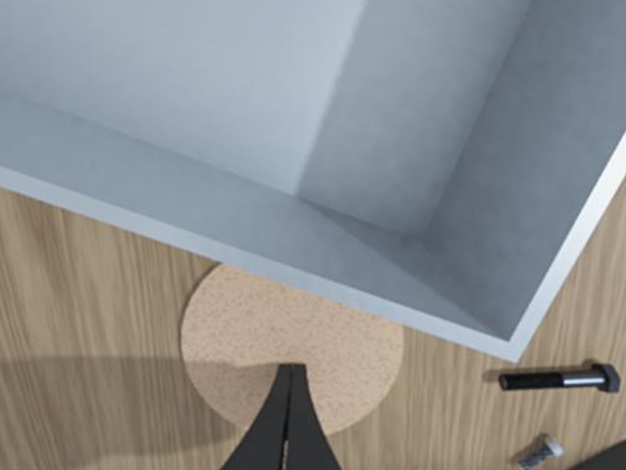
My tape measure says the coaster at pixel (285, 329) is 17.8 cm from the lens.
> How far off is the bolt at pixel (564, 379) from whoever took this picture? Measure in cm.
about 17.9 cm
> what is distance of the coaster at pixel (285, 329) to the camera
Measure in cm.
17.8 cm
